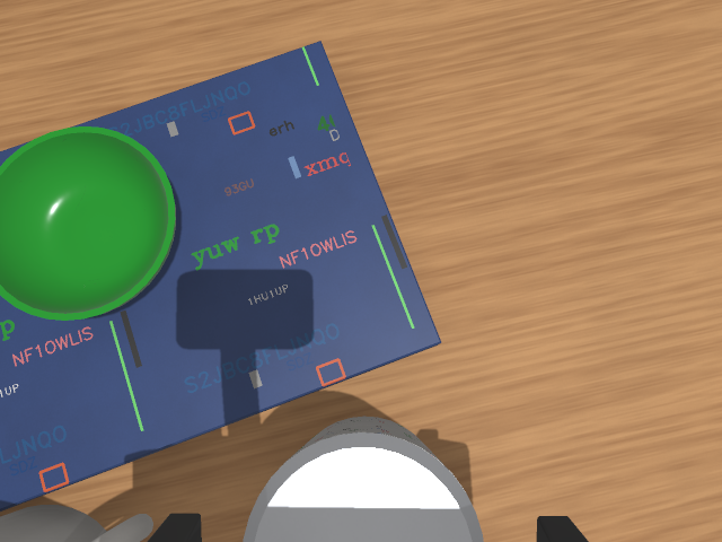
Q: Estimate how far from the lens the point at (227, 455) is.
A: 28.4 cm
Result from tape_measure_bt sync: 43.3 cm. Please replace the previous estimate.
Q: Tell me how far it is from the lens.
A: 43.3 cm
